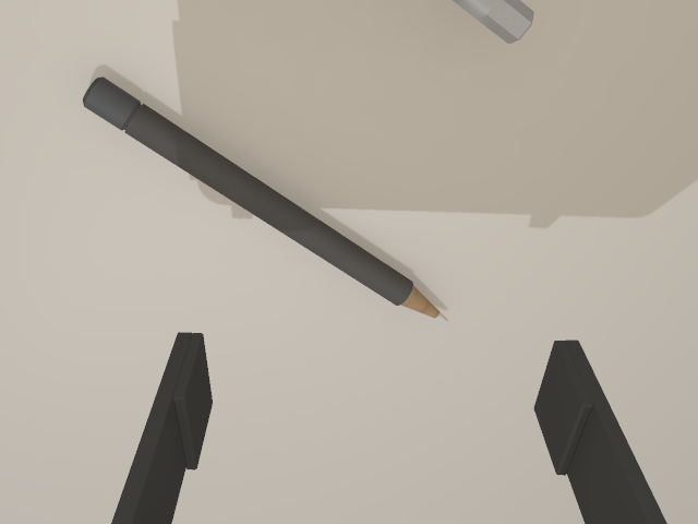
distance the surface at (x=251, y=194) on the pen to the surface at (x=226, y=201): 0.014 metres
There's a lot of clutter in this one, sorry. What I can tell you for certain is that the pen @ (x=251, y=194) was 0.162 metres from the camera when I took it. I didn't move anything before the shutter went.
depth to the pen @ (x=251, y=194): 0.162 metres
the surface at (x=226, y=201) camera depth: 0.173 metres
